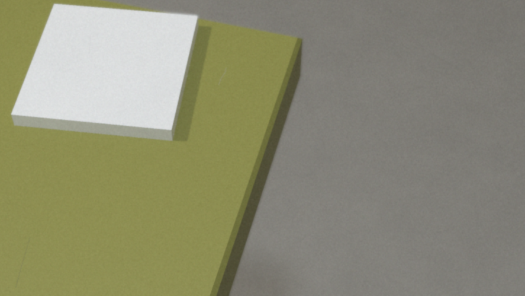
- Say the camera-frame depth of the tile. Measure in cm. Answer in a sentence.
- The depth is 40.7 cm.
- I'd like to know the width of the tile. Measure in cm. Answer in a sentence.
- It's about 7 cm across.
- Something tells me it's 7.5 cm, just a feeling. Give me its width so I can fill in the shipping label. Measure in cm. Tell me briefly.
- Close to 7 cm.
